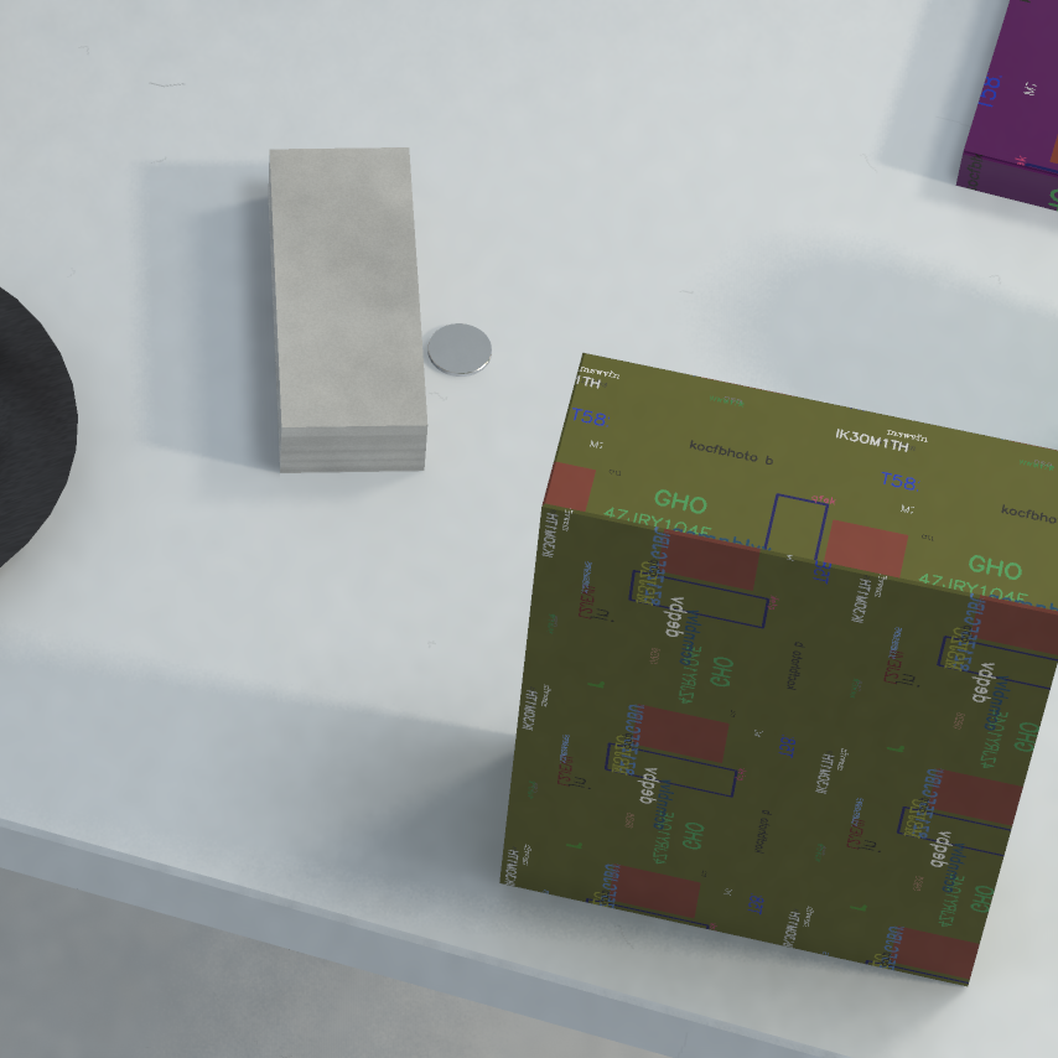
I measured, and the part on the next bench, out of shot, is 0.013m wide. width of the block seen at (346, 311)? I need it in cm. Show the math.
Distance from the camera ≈ 163.2 cm
Endpoints: (274, 312), (419, 306)
Apparent size = √((419 - 274)² + (312 - 306)²) = 145 px
Focal length ≈ 4650 px
True size = distance from the camera · apparent size / focal length = 163.2 · 145 / 4650 = 5.1 cm
